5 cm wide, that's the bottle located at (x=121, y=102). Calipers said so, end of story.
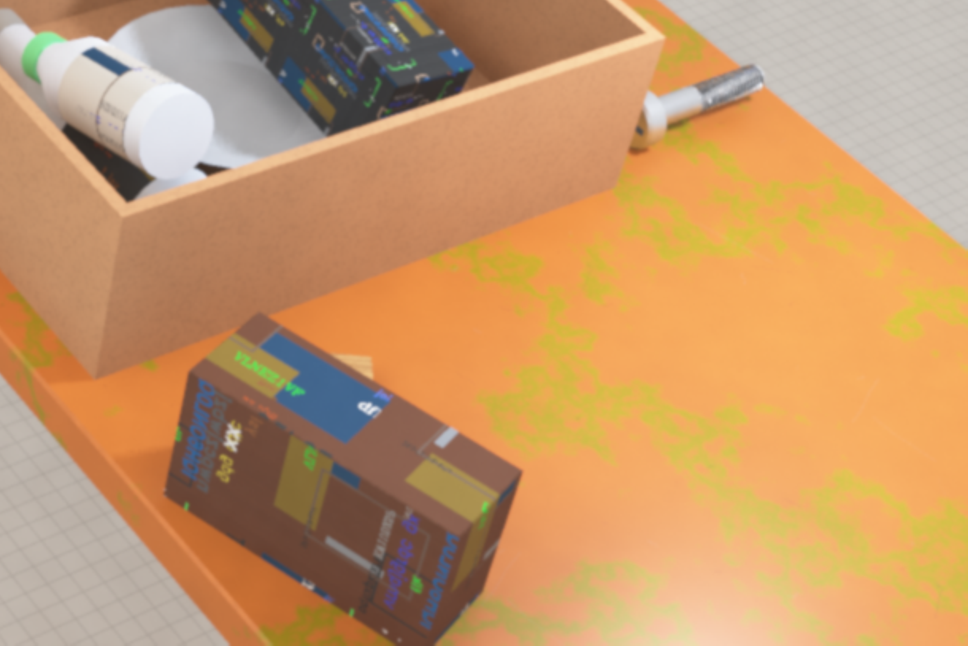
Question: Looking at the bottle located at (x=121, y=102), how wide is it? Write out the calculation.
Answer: Real size ~ 5.0 cm (your figure)
No estimate is needed, so the answer is 5.0 cm.
